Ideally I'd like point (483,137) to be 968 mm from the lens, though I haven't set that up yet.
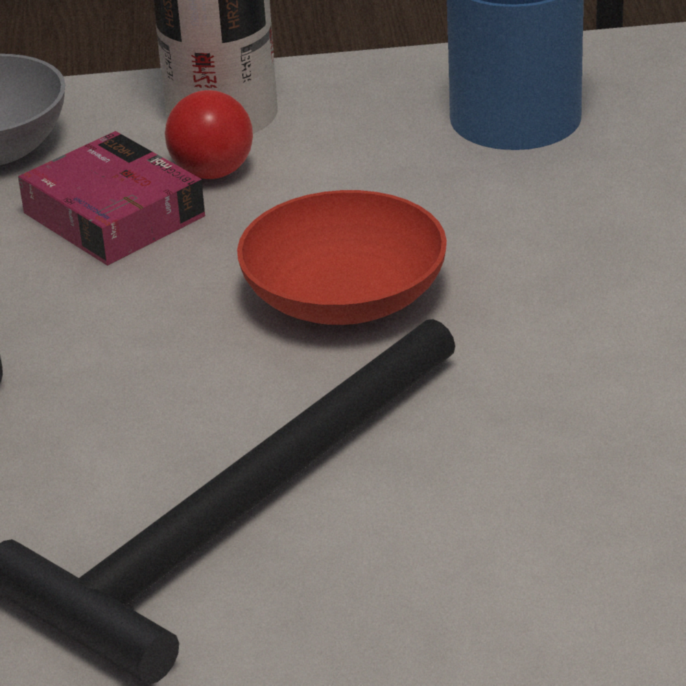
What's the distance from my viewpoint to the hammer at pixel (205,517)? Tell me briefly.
Somewhere near 1067 mm.
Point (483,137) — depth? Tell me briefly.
Around 1388 mm.
